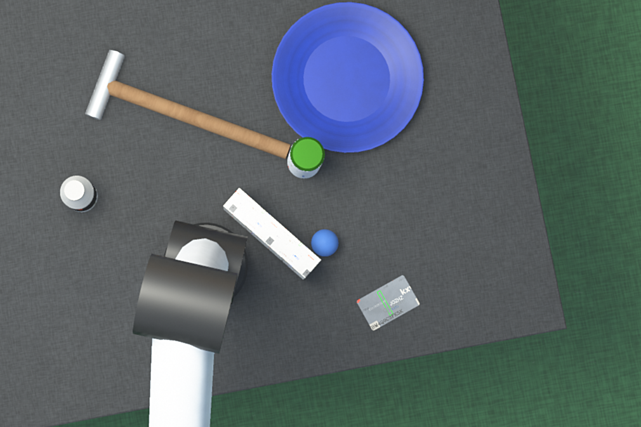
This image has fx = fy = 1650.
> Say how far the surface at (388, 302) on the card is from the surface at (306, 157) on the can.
About 0.29 m apart.
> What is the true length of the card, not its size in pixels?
It measures roughly 0.08 m.
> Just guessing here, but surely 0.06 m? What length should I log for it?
0.08 m.
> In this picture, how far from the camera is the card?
It's about 2.61 m away.
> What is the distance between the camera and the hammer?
Maybe 2.62 m.
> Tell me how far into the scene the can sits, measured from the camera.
2.5 m, roughly.
